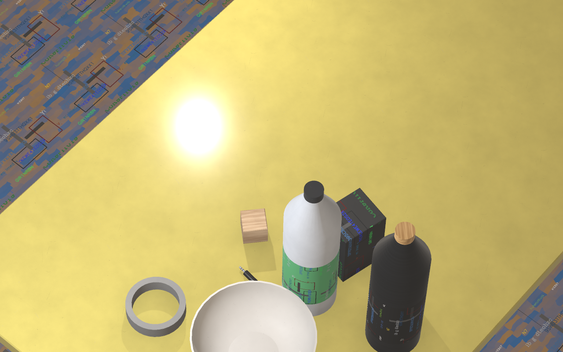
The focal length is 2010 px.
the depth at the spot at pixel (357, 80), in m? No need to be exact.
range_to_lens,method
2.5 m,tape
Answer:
2.5 m
